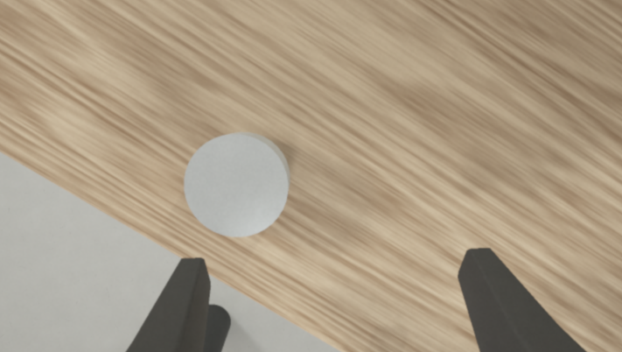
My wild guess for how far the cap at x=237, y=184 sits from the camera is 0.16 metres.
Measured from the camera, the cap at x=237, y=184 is 0.121 metres away.
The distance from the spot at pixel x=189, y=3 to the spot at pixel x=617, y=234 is 0.162 metres.
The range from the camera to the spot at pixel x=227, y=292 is 0.997 metres.
